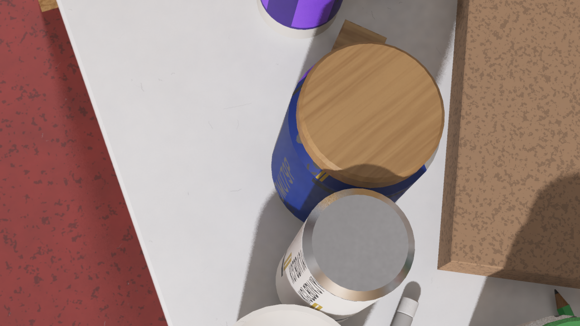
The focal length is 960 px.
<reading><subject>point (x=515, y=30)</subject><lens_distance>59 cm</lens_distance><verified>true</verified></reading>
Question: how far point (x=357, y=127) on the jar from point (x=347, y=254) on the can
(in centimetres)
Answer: About 6.8 cm.

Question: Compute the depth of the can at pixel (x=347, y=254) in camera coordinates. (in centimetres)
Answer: About 43.7 cm.

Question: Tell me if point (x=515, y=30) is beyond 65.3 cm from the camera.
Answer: Nope.

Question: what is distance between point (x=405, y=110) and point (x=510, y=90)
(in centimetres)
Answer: About 13.1 cm.

